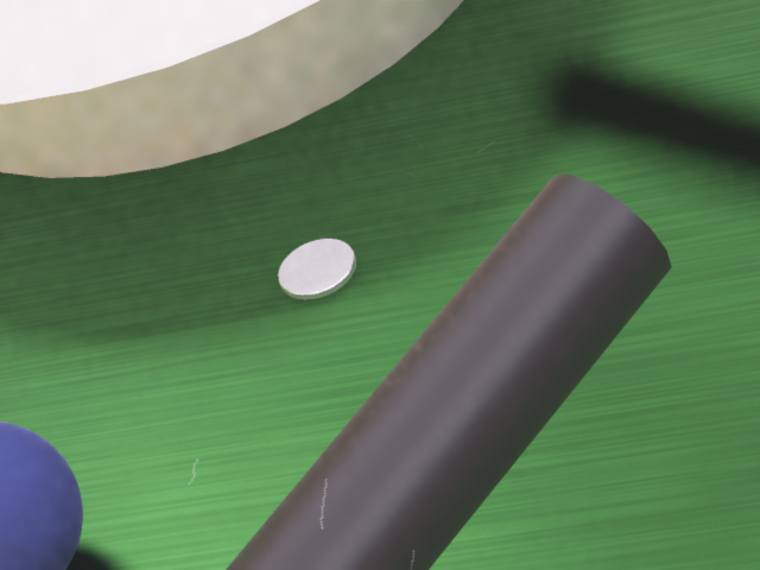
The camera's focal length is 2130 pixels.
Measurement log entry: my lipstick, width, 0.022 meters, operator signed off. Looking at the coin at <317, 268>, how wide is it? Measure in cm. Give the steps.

Distance ≈ 50.2 cm
Endpoints: (281, 287), (351, 251)
Apparent span = √((351 - 281)² + (287 - 251)²) = 79 px
Physical span = distance × apparent span / focal length = 50.2 × 79 / 2130 = 1.9 cm
